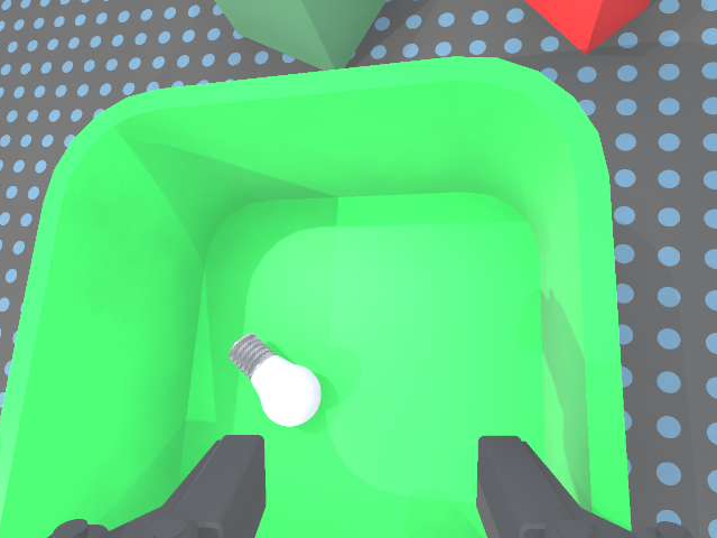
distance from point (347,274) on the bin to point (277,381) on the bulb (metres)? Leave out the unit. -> 0.052
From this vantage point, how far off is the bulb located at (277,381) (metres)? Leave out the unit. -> 0.172
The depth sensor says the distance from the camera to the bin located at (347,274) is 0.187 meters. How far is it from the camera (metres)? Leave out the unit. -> 0.187
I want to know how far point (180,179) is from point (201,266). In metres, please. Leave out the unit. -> 0.043
